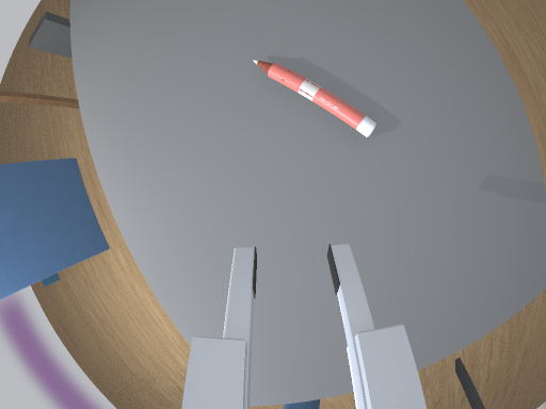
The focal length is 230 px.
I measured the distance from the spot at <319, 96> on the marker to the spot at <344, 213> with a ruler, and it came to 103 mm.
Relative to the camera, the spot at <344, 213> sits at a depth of 199 mm.
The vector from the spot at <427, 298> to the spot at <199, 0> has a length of 419 mm.
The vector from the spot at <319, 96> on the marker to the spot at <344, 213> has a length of 103 mm.
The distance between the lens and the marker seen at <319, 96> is 172 mm.
